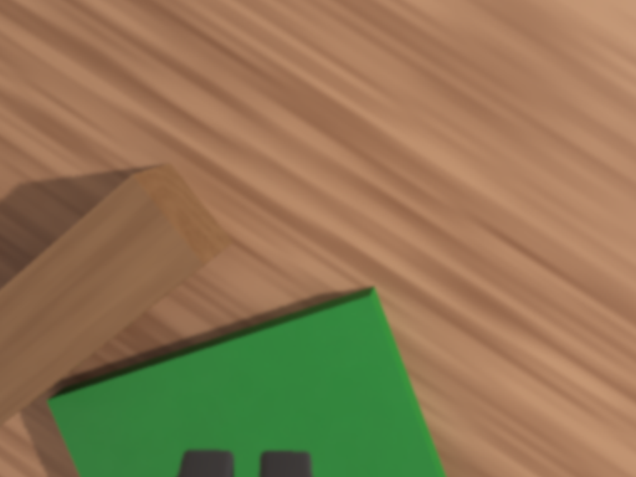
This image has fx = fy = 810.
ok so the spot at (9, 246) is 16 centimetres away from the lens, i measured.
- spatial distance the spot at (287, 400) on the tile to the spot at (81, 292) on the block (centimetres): 4.2
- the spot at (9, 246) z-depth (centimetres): 16
